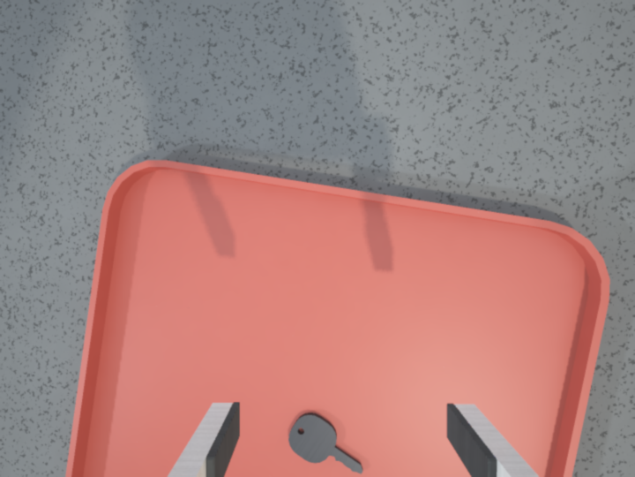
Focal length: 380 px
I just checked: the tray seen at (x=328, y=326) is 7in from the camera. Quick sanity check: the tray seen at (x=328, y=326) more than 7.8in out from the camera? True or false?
False
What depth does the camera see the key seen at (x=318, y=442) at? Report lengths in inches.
~7in
